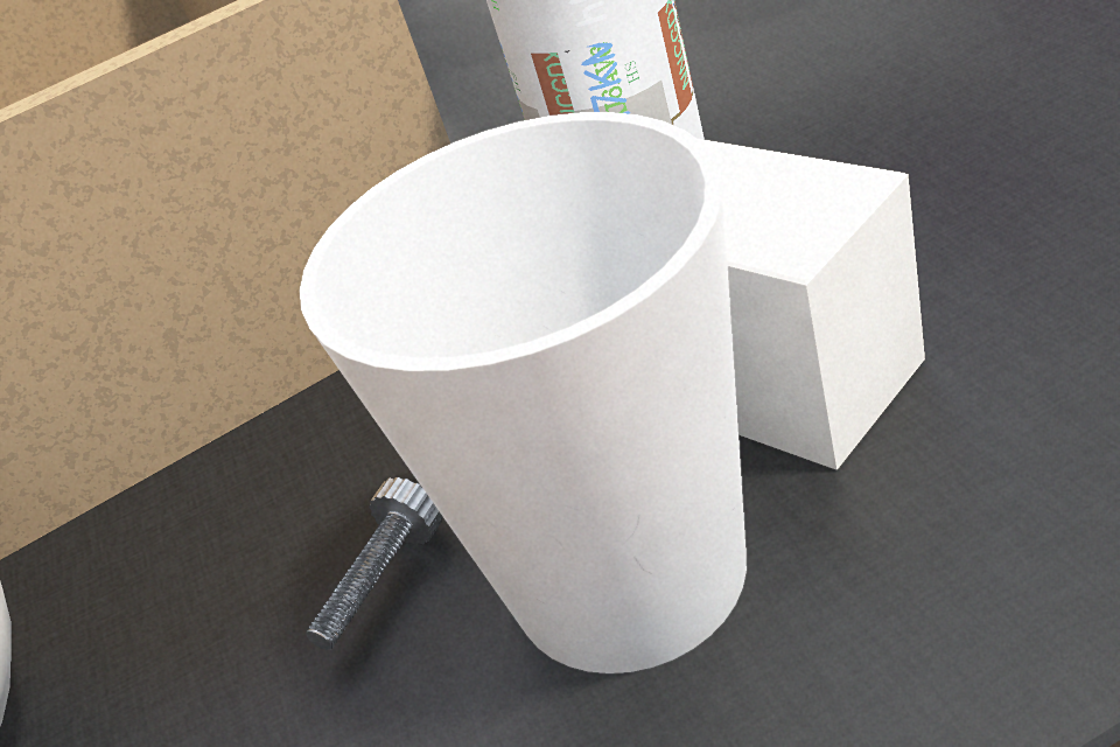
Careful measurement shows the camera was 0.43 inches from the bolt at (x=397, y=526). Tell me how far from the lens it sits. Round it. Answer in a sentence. It looks closer to 12 inches, so I'd double-check that 0.43 inches.
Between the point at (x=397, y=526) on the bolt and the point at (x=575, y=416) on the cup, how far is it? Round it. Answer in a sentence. That's roughly 5 inches.
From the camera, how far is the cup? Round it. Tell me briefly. Approximately 8 inches.
